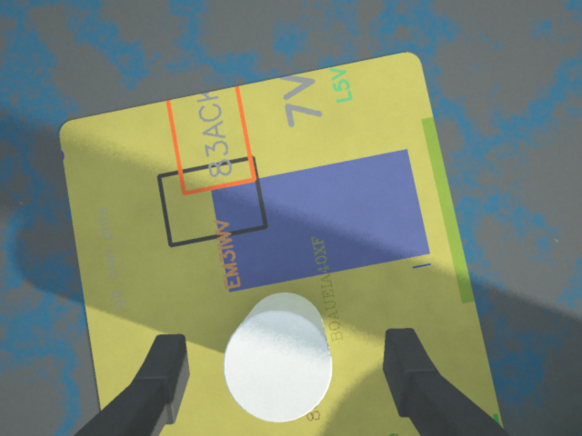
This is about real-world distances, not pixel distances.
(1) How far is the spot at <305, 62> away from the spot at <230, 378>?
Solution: Approximately 19.8 cm.
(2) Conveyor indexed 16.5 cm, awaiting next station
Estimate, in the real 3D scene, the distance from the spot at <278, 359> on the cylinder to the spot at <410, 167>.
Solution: Straight line: 14.7 cm.
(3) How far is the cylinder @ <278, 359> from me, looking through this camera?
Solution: About 17.7 cm from the camera.
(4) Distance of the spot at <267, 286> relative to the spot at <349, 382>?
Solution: Estimated: 7.9 cm.
